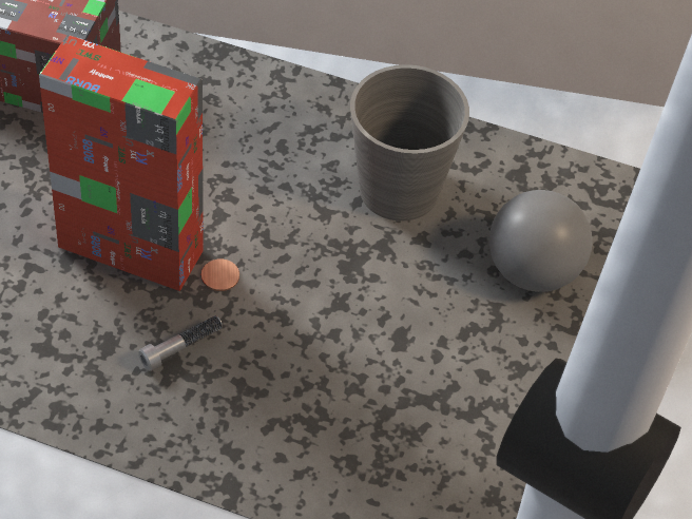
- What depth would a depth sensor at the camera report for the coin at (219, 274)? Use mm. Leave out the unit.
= 1157
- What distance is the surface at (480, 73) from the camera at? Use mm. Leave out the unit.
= 1760
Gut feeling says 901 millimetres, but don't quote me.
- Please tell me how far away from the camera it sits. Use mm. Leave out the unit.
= 1760
